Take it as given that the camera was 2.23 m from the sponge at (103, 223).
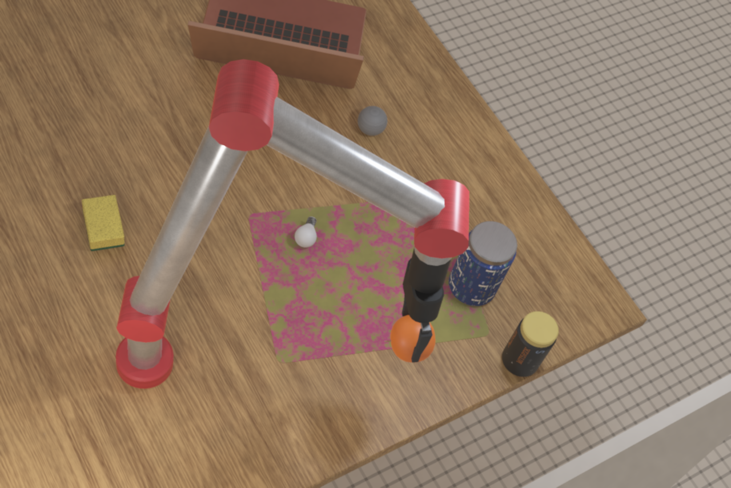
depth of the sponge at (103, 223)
Using the given value, 2.23 m.
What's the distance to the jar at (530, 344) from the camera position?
The depth is 2.14 m.
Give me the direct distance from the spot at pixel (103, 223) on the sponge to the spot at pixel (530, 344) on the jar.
It comes to 0.87 m.
